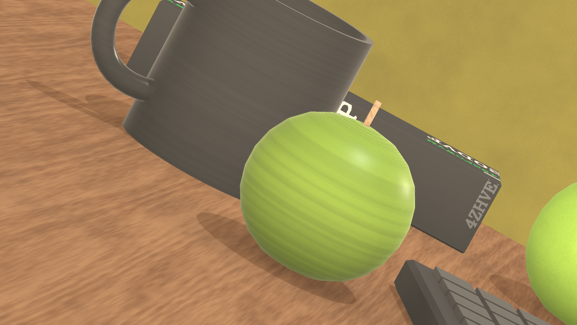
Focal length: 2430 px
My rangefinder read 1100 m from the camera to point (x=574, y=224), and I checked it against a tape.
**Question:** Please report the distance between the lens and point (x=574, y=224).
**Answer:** It looks closer to 1078 millimeters, so I'd double-check that 1100 m.

